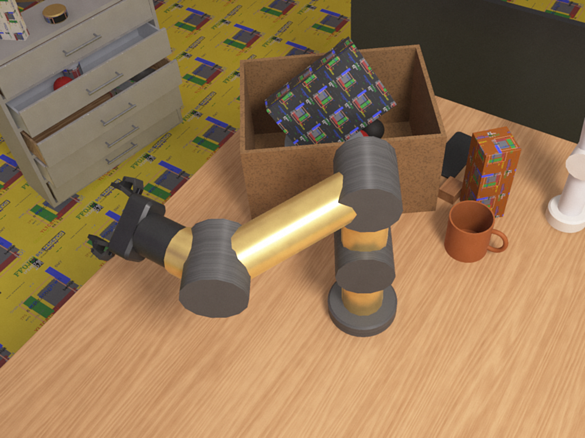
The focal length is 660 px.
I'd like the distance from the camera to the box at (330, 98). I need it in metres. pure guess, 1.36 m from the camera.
That's 1.31 m.
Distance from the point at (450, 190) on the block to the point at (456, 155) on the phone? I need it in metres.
Looks like 0.13 m.
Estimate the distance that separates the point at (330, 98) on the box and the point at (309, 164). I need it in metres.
Approximately 0.14 m.
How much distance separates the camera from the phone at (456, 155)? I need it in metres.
About 1.54 m from the camera.
